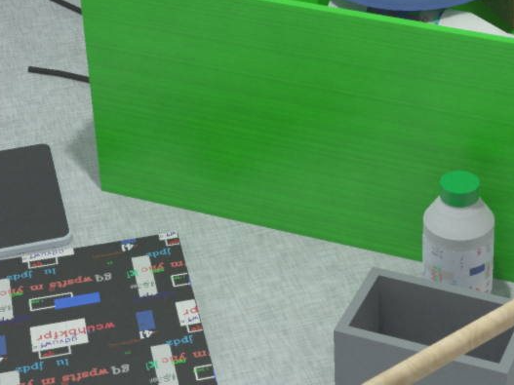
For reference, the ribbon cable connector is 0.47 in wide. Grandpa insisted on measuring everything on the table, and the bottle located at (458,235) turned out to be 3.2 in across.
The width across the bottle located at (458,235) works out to 3.2 in.
